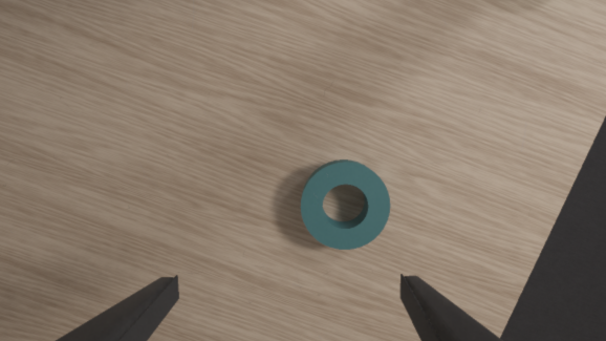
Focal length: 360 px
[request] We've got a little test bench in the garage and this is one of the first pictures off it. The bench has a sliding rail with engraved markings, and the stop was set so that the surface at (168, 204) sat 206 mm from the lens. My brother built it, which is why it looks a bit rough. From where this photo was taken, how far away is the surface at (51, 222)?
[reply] 209 mm
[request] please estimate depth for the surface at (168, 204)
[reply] 206 mm
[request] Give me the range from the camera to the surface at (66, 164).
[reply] 204 mm
